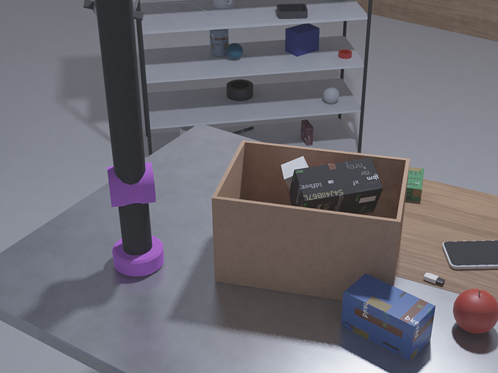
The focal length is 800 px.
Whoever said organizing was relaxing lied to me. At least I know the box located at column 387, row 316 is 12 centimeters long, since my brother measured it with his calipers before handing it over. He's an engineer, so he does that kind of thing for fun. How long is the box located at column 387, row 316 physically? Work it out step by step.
Actual size = 12.0 cm (from the question)
No estimate is needed, so the answer is 12.0 cm.
